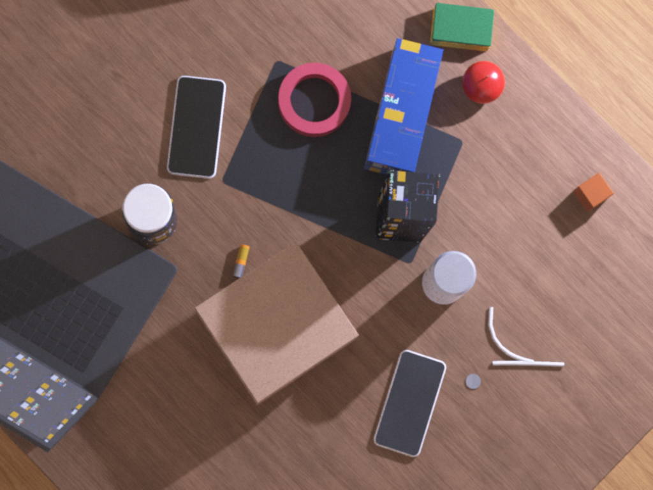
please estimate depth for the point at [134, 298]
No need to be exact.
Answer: 8 feet
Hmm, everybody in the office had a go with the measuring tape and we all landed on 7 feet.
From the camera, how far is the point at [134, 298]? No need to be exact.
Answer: 7 feet
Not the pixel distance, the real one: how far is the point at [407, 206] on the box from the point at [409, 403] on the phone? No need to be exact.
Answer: 1 foot
